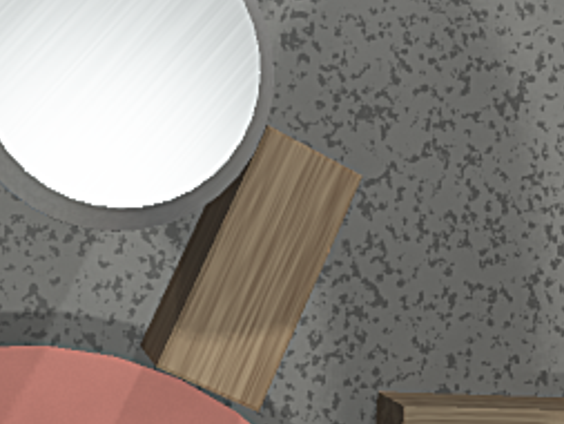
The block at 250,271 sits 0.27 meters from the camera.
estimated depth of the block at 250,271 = 0.27 meters
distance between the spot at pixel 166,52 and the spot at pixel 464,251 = 0.254 meters
